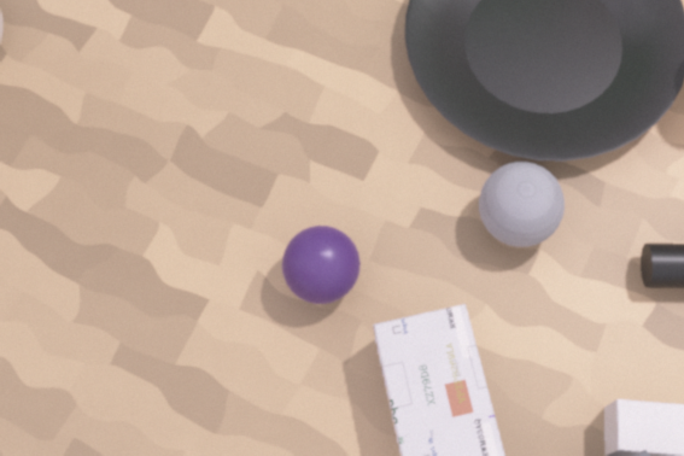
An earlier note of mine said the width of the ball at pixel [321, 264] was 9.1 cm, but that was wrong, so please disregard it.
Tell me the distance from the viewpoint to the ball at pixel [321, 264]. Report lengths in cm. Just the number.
46.5

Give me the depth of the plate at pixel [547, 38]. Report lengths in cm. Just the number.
55.8

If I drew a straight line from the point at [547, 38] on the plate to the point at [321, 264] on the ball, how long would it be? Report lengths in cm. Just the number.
21

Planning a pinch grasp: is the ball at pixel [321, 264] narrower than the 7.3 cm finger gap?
yes

